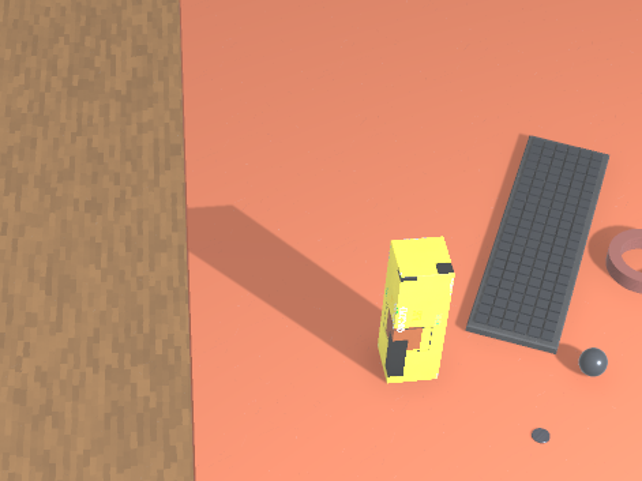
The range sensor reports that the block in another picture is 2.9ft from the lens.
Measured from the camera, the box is 6.9ft away.
